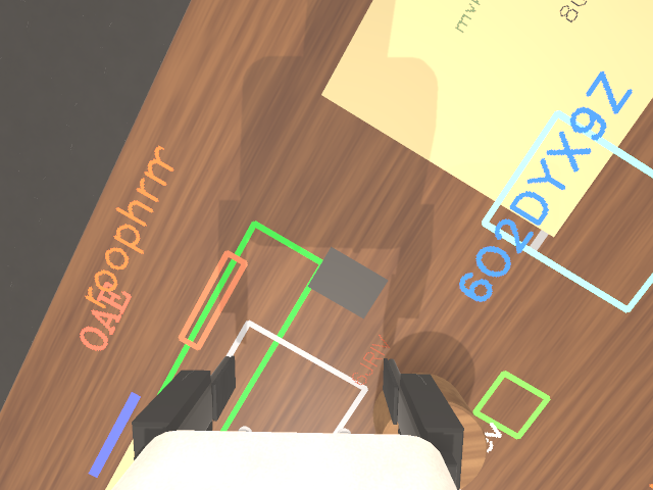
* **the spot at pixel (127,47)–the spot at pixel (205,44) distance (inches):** 34.9
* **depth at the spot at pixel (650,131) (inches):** 6
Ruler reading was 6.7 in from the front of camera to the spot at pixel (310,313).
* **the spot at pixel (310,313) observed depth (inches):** 6.7
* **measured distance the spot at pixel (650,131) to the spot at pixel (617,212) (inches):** 1.8
